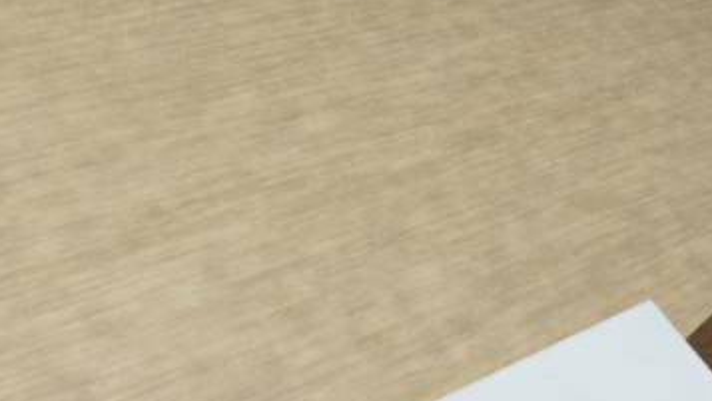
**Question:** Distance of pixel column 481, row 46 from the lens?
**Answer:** approximately 1718 millimetres

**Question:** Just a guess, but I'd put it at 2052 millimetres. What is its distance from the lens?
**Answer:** approximately 1718 millimetres

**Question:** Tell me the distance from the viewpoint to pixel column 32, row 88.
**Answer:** approximately 1406 millimetres

